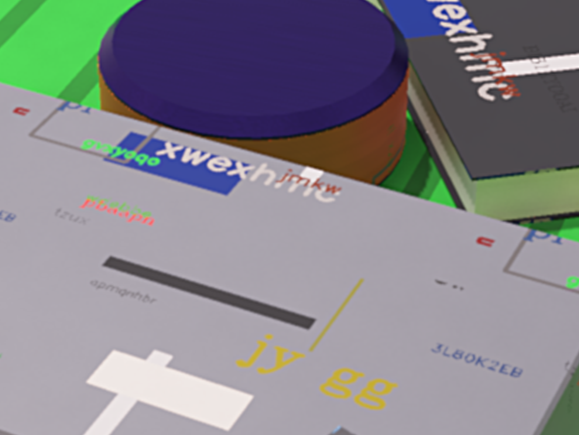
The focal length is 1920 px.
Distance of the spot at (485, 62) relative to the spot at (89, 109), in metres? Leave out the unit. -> 0.187
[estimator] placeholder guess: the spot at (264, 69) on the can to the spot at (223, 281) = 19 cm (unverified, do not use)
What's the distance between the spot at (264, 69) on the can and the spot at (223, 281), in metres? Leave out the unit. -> 0.174
